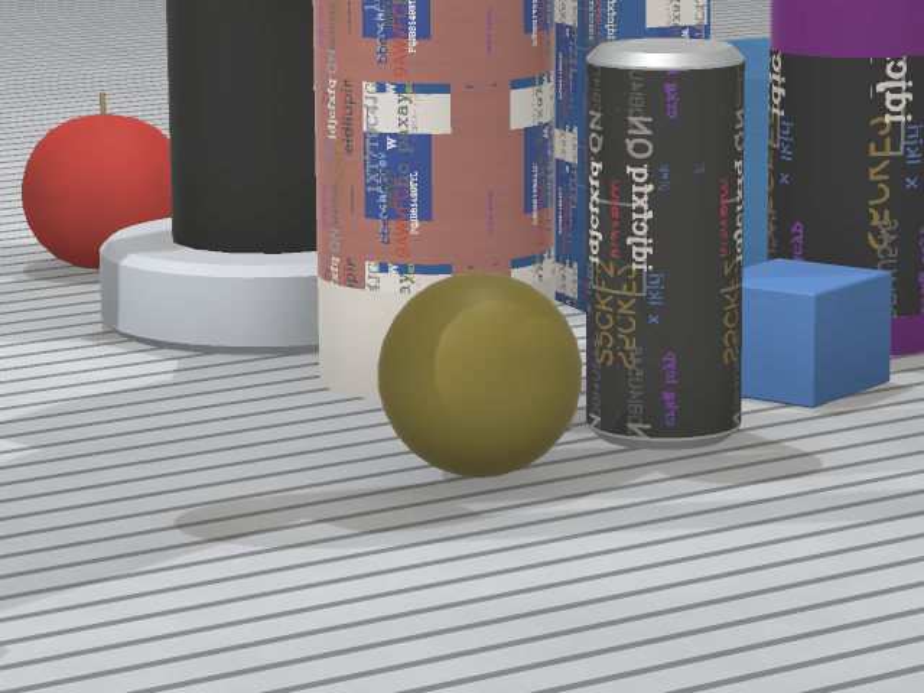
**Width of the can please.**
5.2 cm, roughly.

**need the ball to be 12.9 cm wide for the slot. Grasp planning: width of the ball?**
6.5 cm or so.

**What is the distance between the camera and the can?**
Around 107.7 cm.

